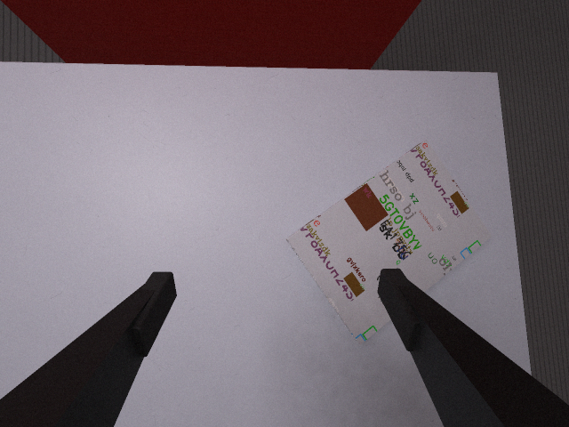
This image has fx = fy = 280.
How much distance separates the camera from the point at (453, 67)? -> roughly 57in
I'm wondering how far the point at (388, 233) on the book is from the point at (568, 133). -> roughly 72in
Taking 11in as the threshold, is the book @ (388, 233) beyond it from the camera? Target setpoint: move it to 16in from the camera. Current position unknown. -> yes
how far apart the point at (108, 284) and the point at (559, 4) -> roughly 96in
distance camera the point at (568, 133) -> roughly 59in
